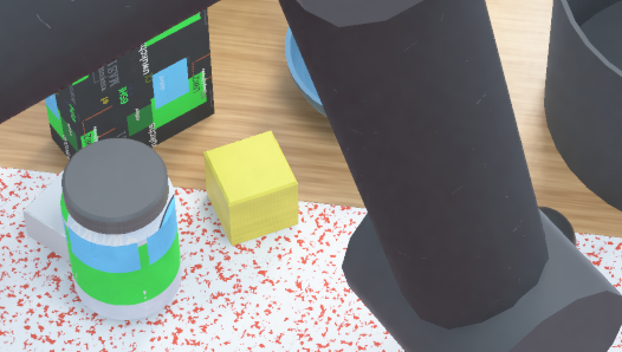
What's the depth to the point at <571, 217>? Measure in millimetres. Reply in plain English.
Seen from the camera, the point at <571, 217> lies at a depth of 1183 mm.

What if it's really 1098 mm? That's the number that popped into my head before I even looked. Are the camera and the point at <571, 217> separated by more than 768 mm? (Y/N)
Y

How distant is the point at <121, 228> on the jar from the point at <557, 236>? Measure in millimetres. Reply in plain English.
Between the point at <121, 228> on the jar and the point at <557, 236>, the distance is 255 mm.

